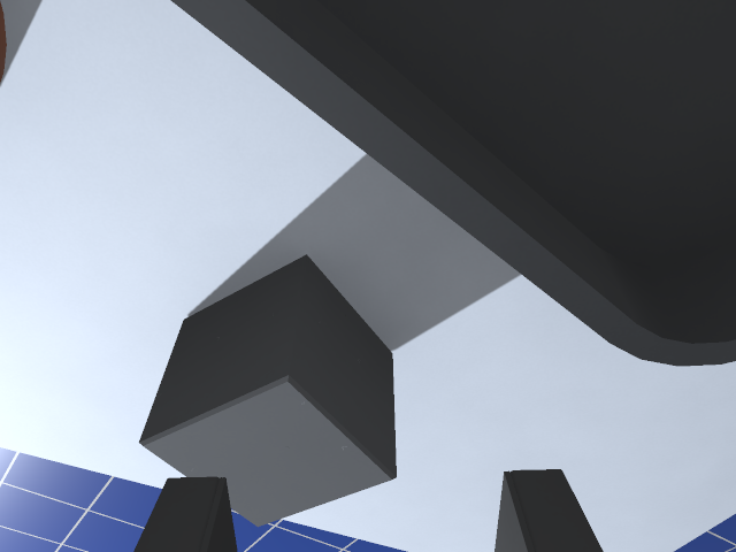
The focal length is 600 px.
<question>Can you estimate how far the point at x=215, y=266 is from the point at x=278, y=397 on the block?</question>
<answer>1.9 inches.</answer>
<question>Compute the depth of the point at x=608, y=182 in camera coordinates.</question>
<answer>5.3 inches.</answer>
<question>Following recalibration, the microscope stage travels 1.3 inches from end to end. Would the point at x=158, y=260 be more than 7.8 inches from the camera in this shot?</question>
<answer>No.</answer>
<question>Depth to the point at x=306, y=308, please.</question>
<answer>5.5 inches.</answer>
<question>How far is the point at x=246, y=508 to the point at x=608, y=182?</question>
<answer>4.6 inches.</answer>
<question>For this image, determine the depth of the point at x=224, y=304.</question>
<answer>6.2 inches.</answer>
